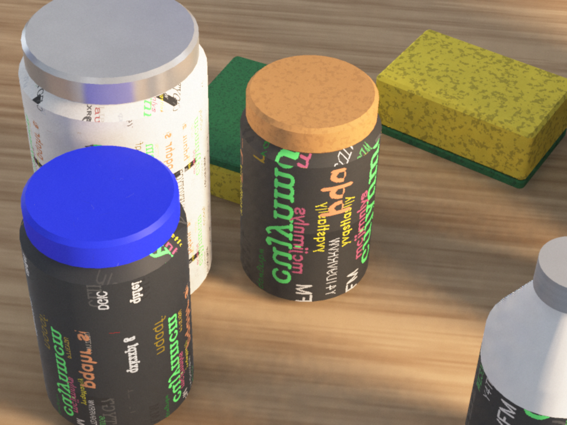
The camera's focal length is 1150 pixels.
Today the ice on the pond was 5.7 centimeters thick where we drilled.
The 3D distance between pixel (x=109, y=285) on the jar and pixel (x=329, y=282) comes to 15.7 centimeters.
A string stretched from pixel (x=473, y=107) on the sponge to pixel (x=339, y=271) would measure 14.9 centimeters.
